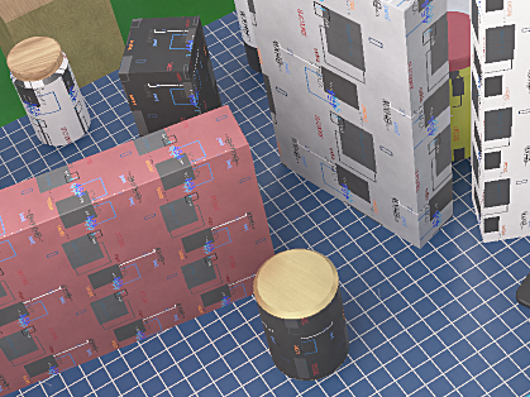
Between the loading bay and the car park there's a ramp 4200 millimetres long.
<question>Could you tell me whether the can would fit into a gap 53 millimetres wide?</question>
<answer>no</answer>
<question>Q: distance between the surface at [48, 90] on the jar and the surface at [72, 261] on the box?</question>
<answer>Roughly 292 millimetres.</answer>
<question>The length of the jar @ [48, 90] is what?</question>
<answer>Probably 123 millimetres.</answer>
